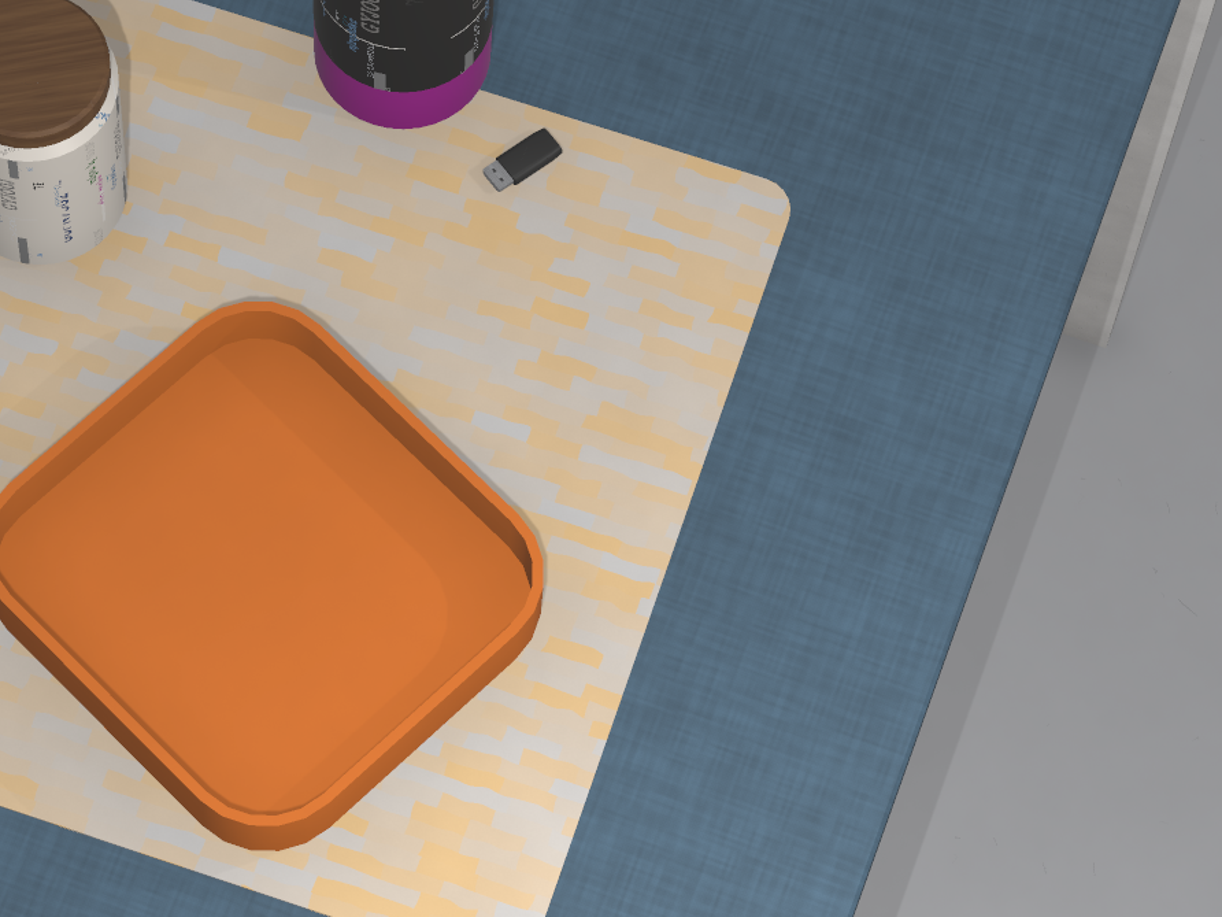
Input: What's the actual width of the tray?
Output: About 0.22 m
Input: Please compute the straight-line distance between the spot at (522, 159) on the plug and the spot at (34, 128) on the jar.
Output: About 0.27 m
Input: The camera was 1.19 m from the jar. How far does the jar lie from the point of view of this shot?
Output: 1.19 m
